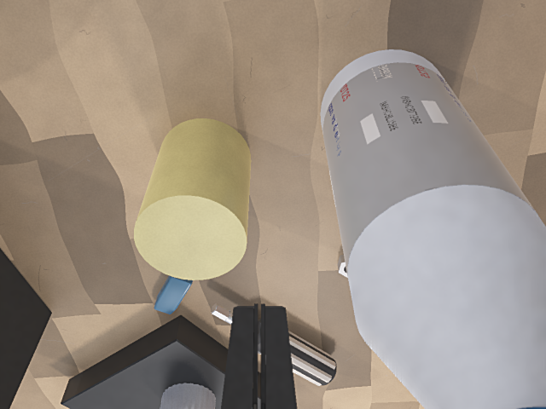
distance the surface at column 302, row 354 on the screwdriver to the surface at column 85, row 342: 145 millimetres
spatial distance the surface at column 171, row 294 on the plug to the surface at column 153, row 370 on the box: 60 millimetres
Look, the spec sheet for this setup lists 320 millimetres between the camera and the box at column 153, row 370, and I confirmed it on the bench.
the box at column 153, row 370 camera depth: 320 millimetres
